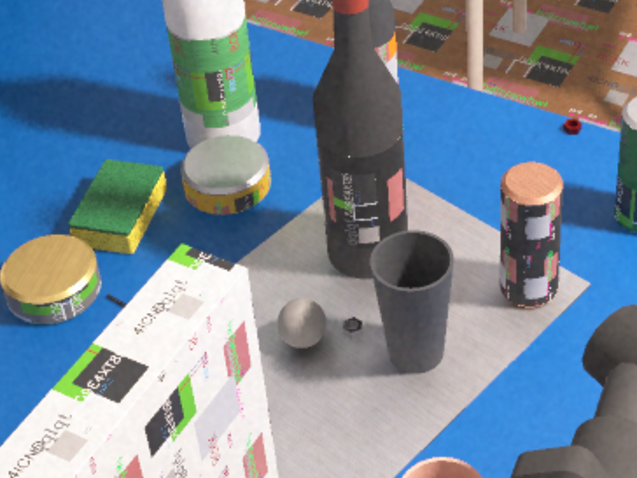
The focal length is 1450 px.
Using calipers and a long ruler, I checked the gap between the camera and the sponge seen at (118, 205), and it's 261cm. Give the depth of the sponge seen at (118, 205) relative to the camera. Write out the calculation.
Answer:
Depth = 261.0 cm (your figure)
There's nothing to calculate: the depth is 261.0 cm.
